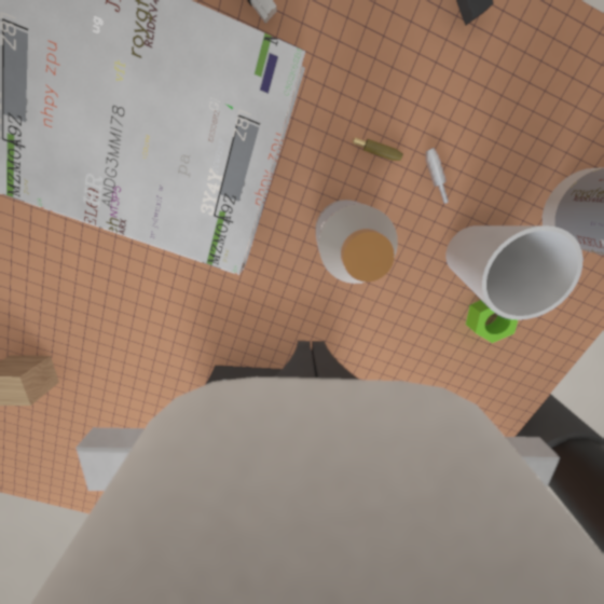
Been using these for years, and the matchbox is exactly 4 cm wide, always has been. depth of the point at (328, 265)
21.1 cm
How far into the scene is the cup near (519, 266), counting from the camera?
26.1 cm
